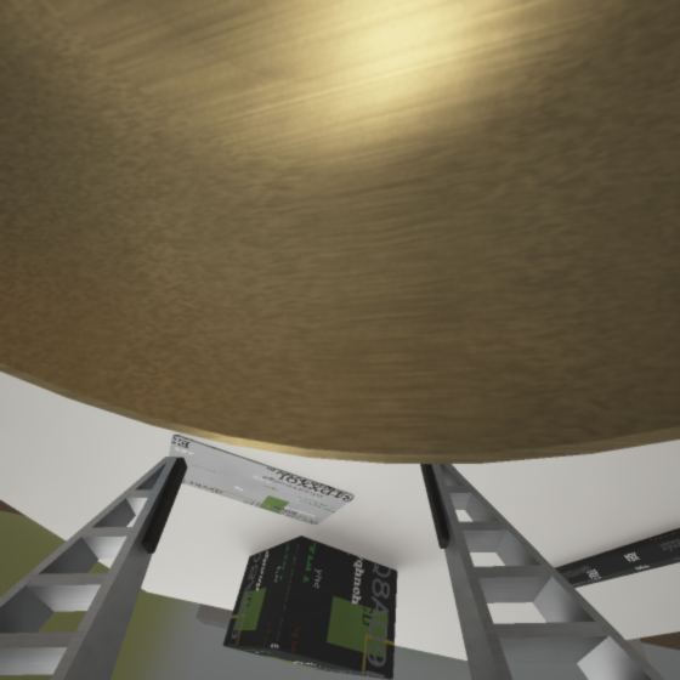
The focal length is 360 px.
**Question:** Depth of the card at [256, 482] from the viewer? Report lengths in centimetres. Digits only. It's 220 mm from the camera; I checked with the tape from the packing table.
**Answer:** 22

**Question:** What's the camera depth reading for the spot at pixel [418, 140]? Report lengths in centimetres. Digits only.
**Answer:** 7.1

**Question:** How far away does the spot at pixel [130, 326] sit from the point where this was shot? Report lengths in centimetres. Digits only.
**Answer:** 8

